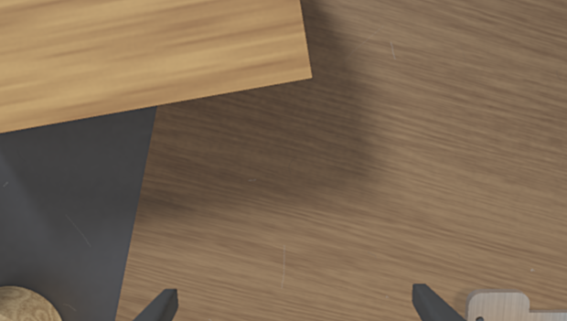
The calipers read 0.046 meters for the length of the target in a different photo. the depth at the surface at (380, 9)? 0.173 meters
